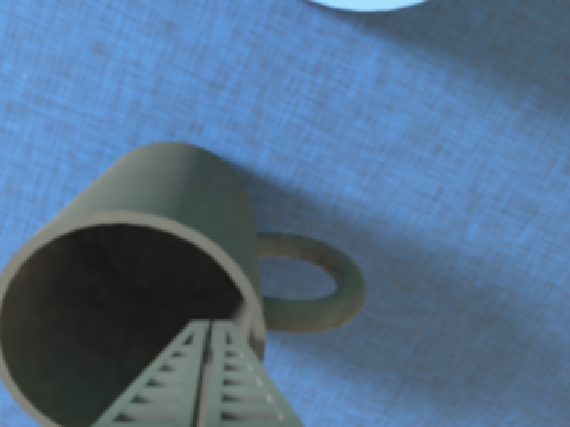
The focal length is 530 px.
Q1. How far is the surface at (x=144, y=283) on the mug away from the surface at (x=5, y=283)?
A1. Approximately 11.2cm

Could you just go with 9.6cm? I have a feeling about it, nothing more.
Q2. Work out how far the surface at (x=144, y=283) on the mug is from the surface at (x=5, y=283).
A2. Approximately 11.2cm

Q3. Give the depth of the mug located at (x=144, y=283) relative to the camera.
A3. Approximately 24cm

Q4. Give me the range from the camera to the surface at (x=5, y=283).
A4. Approximately 12.9cm

